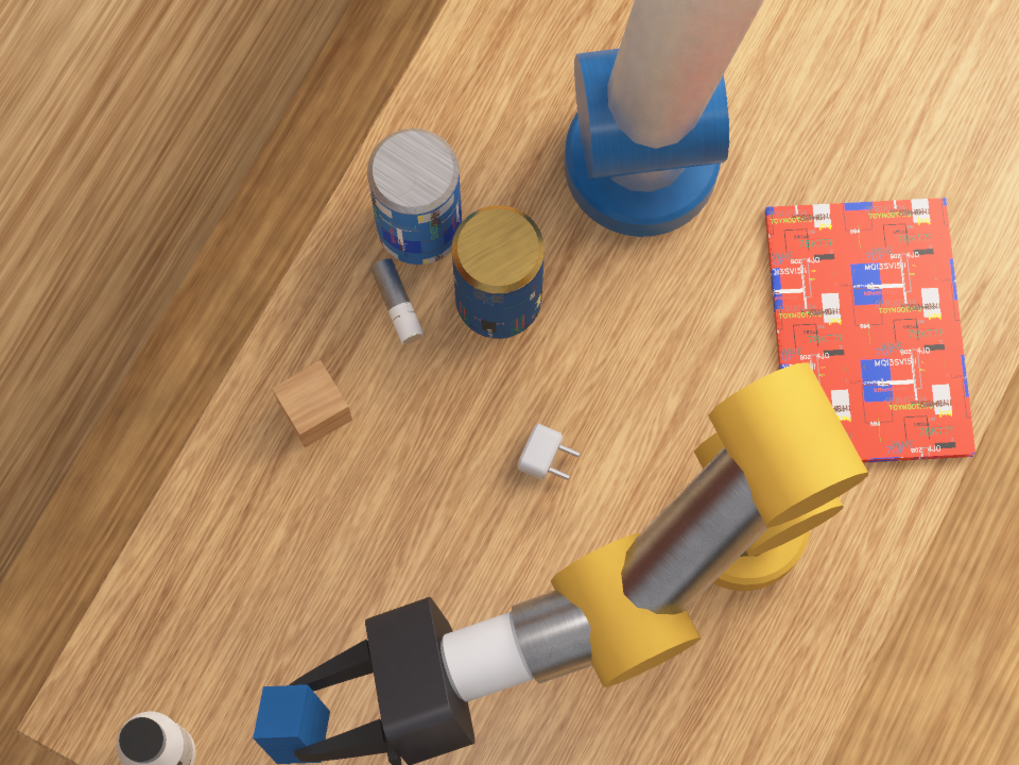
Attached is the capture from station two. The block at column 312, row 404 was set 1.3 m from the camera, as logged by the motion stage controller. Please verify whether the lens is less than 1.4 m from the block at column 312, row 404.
yes
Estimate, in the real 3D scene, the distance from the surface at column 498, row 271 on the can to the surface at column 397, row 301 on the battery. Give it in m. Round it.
around 0.1 m
